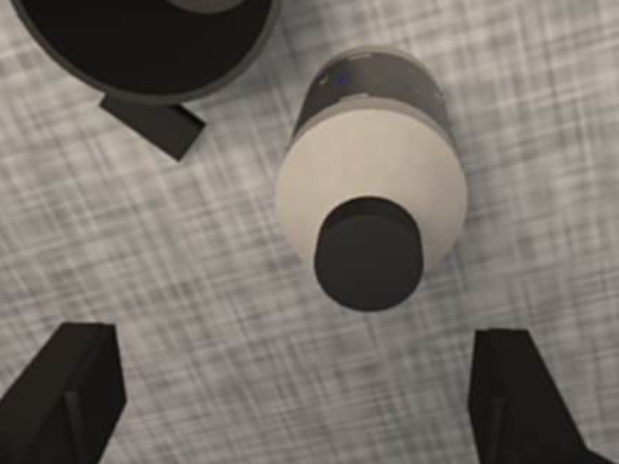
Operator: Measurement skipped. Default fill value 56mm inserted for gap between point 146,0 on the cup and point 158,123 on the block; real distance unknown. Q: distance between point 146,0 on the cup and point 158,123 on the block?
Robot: 51mm.
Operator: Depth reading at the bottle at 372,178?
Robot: 210mm.
